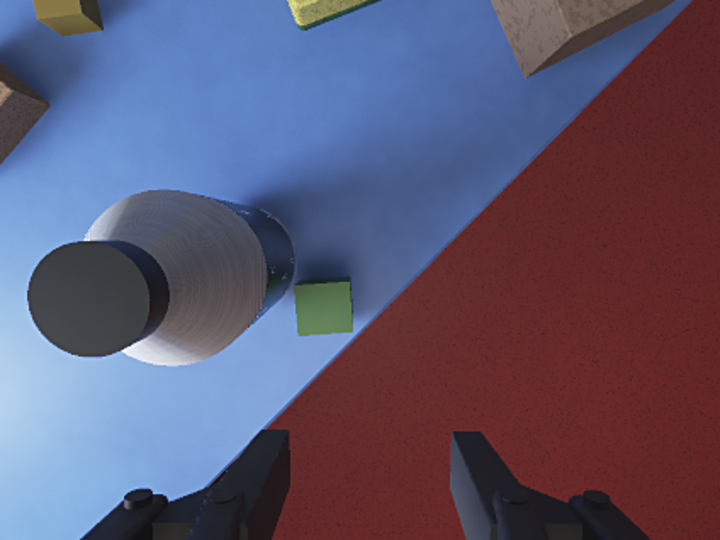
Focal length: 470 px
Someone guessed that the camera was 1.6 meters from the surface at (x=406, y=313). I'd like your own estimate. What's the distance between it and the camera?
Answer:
1.255 meters
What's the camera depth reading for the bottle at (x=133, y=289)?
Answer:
0.123 meters
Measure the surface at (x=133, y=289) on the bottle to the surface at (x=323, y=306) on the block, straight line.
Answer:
0.146 meters
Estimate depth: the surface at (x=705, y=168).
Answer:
1.23 meters
